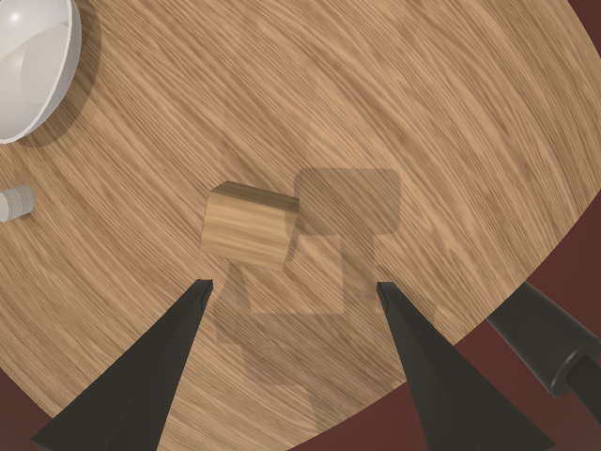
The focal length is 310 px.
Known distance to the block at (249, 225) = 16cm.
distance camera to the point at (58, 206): 20cm.
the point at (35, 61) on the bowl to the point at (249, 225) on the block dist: 23cm.
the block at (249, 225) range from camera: 16cm.
